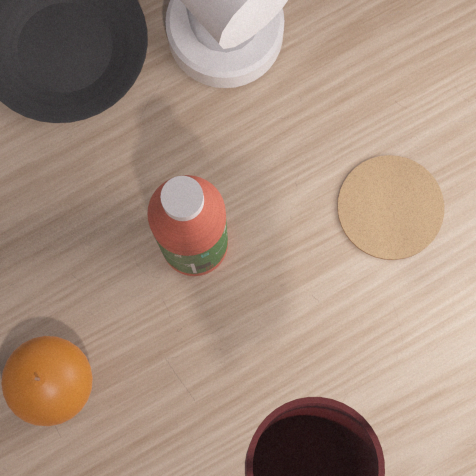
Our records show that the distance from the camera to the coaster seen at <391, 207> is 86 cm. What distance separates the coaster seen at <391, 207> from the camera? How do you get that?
Distance = 86.0 cm, as given
So the depth is 86.0 cm.
